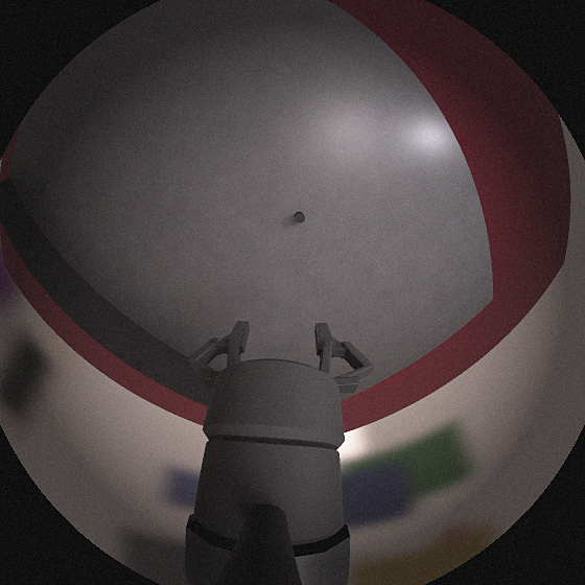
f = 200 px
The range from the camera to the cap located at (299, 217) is 337 mm.
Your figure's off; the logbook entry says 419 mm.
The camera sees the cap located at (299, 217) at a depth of 419 mm.
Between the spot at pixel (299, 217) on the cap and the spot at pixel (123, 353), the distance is 728 mm.
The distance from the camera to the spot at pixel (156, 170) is 339 mm.
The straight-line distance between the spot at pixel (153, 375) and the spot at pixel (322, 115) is 918 mm.
